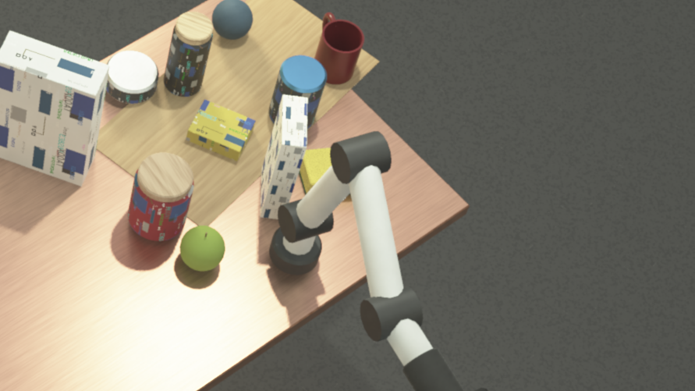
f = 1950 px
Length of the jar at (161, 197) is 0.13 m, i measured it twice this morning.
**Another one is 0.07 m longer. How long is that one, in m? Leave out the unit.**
0.2

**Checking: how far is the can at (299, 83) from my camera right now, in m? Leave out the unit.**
2.87

